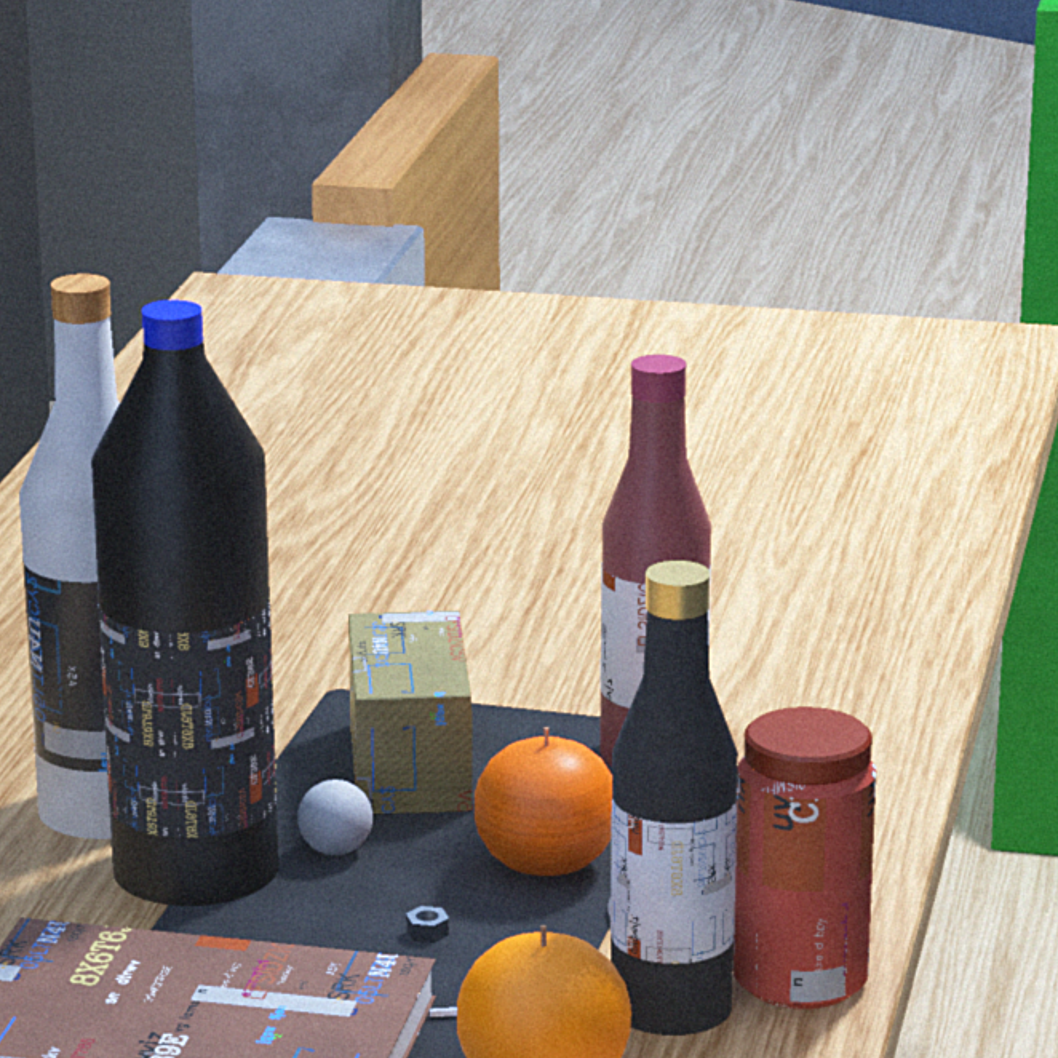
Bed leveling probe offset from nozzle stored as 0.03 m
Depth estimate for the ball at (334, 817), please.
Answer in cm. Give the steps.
Actual size ≈ 3.9 cm
Endpoints: (309, 843), (361, 791)
Apparent size = sqrt((361 - 309)^2 + (843 - 791)^2) = 74 px
Focal length ≈ 3860 px
Distance = focal length * actual size / apparent size = 3860 * 3.9 / 74 = 203.4 cm
